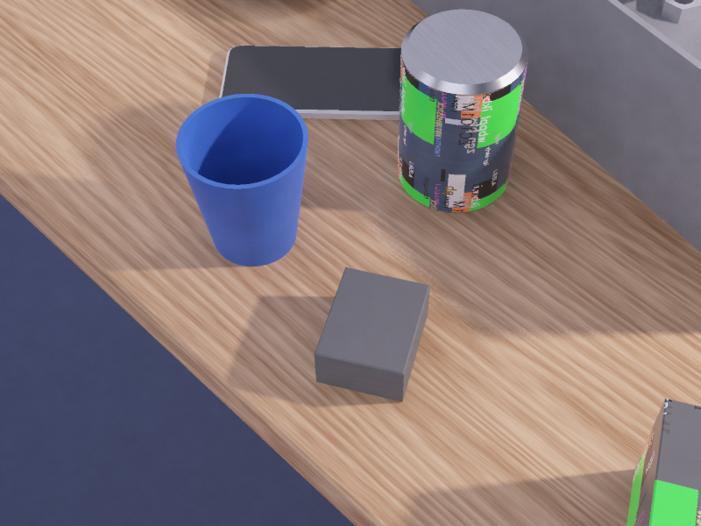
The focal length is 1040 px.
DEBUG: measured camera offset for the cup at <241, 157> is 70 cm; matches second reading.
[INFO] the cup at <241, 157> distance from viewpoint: 70 cm
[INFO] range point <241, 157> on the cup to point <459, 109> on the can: 15 cm
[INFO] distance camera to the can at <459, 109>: 64 cm
